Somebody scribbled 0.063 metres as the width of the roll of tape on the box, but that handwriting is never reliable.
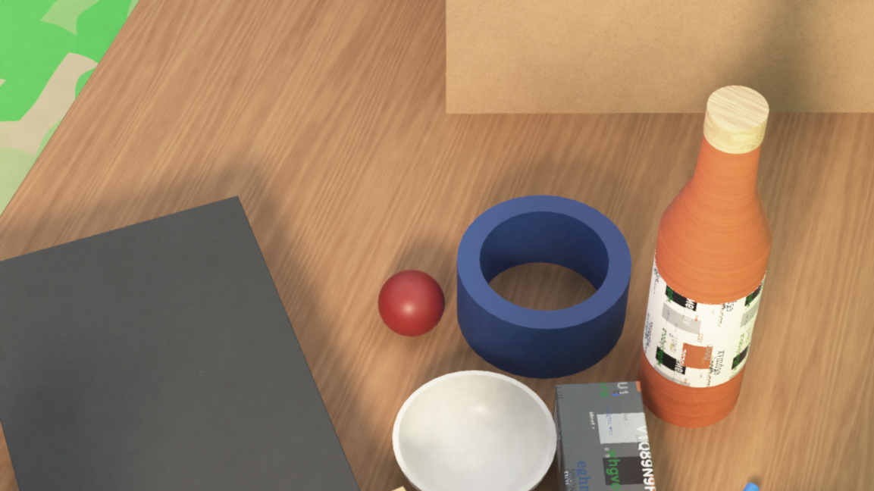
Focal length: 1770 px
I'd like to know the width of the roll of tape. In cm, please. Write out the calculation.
Depth ≈ 102.3 cm
Opposite edges: (456, 284), (628, 289)
Apparent span = √((628 - 456)² + (289 - 284)²) = 172 px
Actual span = depth × apparent span / focal length = 102.3 × 172 / 1770 = 9.9 cm
